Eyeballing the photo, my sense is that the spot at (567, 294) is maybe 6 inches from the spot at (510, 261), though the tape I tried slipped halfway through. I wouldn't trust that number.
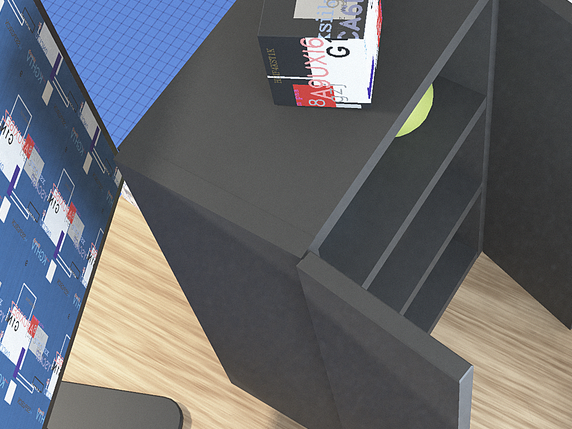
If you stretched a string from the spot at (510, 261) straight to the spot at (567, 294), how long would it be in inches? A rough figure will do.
3 inches
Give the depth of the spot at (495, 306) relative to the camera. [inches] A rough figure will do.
44 inches
